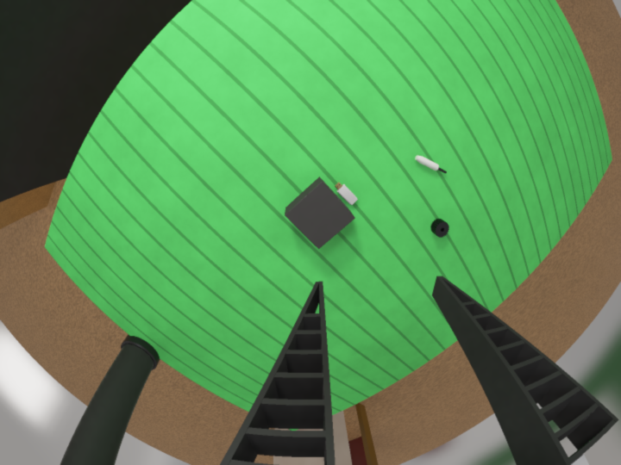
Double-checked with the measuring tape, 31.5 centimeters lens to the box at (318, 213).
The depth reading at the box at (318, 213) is 31.5 centimeters.
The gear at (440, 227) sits 35.5 centimeters from the camera.
